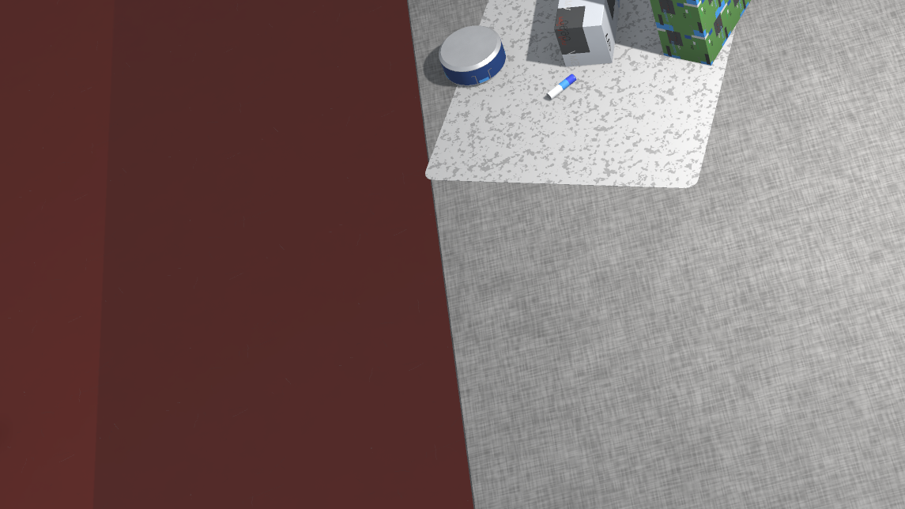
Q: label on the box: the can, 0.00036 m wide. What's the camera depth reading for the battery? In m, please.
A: 2.3 m
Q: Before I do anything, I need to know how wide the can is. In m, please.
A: About 0.08 m, going by the photo. Is 0.00036 m a typo?
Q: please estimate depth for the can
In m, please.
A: 2.34 m
